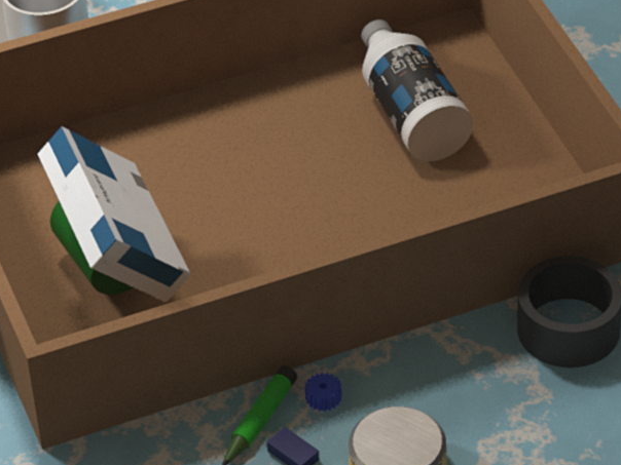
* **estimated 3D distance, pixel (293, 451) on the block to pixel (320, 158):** 38 cm
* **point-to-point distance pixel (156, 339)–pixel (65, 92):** 39 cm
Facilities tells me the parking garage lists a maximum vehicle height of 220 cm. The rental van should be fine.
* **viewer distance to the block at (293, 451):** 237 cm
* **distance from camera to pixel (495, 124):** 267 cm
